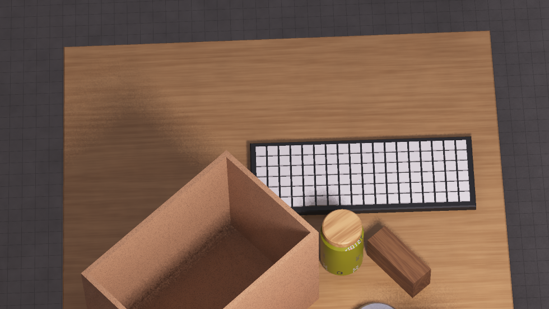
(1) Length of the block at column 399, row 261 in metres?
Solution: That's around 0.11 meters.
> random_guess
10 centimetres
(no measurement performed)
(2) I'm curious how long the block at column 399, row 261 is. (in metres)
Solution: I'd say 0.11 meters.
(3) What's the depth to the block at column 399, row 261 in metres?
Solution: Looks like 4.19 meters.
